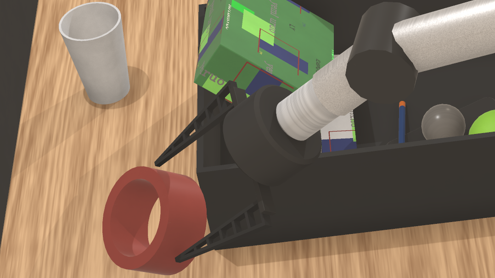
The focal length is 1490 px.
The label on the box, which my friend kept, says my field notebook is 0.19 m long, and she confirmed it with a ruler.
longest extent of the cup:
0.13 m
